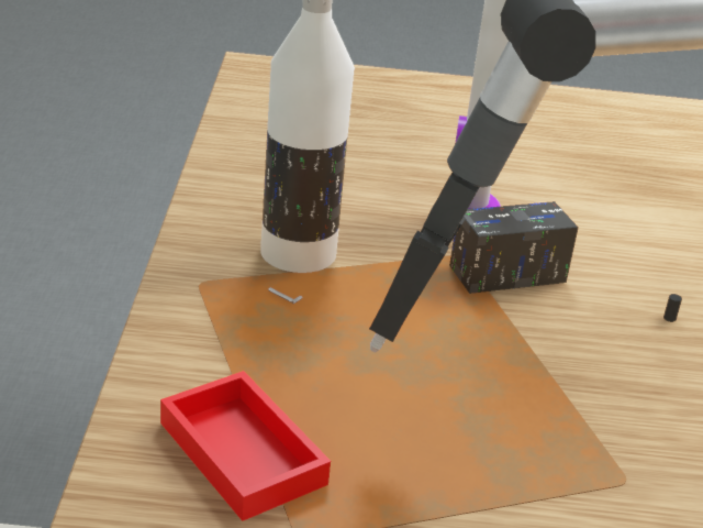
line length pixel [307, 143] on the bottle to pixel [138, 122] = 210 centimeters
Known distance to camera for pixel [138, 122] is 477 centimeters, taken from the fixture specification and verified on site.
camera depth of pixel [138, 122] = 477 centimeters
